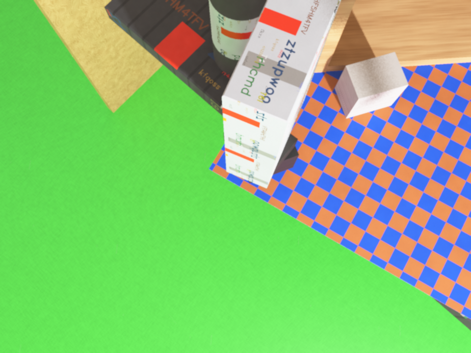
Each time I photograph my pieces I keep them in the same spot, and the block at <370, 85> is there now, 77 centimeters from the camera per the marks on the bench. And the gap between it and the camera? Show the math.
Depth ≈ 77.0 cm (your figure)
Answer: 77.0 cm
